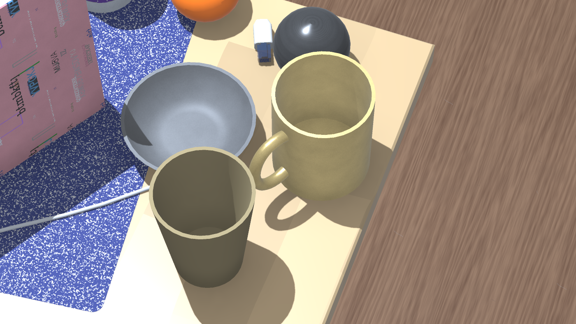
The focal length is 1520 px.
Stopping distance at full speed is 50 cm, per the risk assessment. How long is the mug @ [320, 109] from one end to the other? 13 cm.
